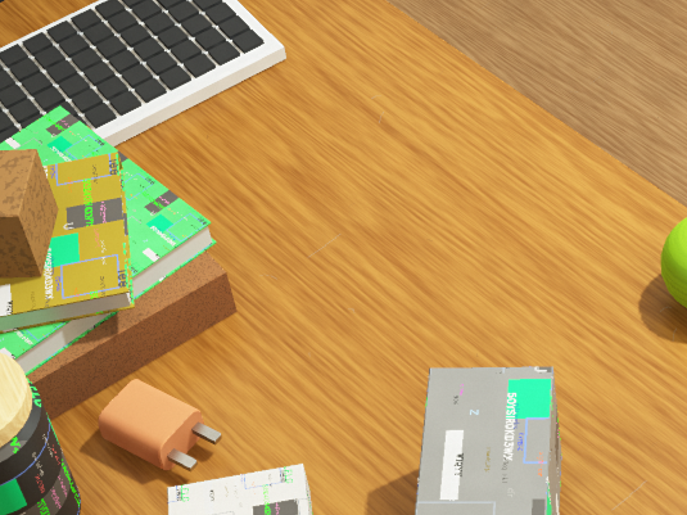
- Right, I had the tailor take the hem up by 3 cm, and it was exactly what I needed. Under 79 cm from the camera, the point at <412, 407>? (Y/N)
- N
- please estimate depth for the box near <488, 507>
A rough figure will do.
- 97 cm.
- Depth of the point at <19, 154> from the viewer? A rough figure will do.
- Close to 113 cm.
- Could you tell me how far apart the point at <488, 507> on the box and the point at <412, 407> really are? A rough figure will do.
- It comes to 16 cm.
